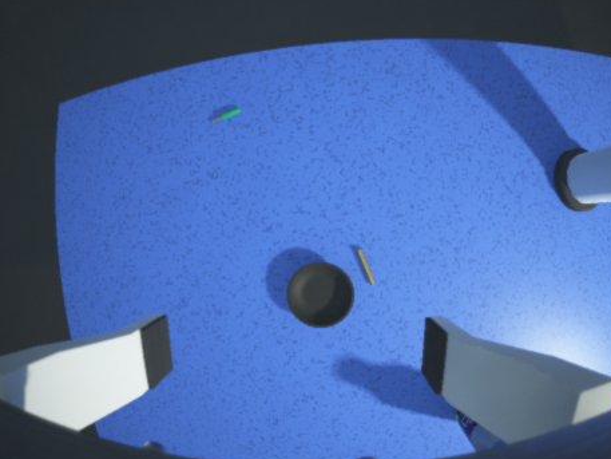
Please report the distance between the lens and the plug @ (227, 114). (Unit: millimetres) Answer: 405 mm.
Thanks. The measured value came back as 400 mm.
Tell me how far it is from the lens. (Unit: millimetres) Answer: 400 mm.
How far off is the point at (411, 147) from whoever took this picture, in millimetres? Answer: 391 mm.
